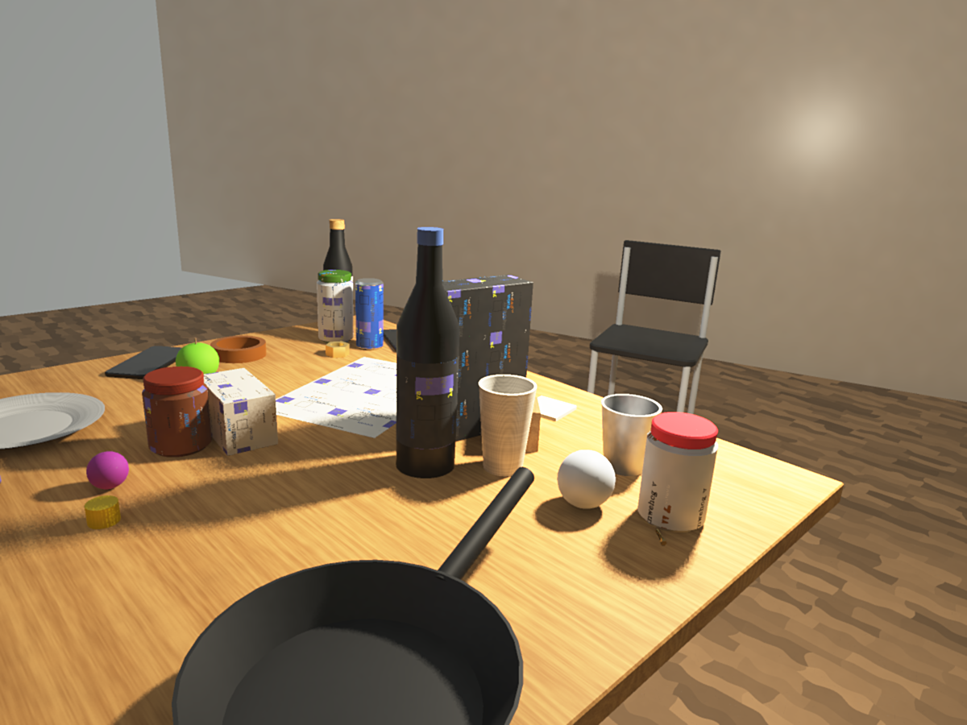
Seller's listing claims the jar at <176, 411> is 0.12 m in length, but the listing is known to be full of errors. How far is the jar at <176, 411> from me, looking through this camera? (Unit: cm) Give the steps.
Physical size ≈ 11.5 cm
Edges: (171, 366), (182, 456)
Apparent size = √((182 − 171)² + (456 − 366)²) = 91 px
Focal length ≈ 670 px
Depth = focal length × physical size / apparent size = 670 × 11.5 / 91 = 84.7 cm
